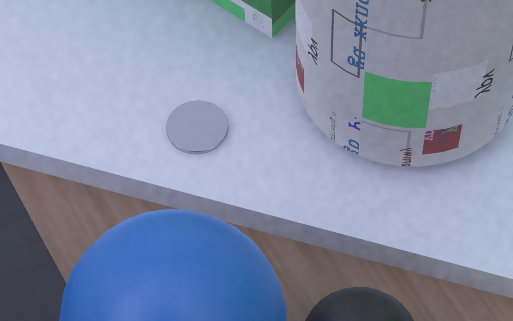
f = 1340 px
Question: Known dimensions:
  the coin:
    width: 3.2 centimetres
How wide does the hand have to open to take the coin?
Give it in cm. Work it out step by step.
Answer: Actual span = 3.2 cm (from the question)
So the width is 3.2 cm.
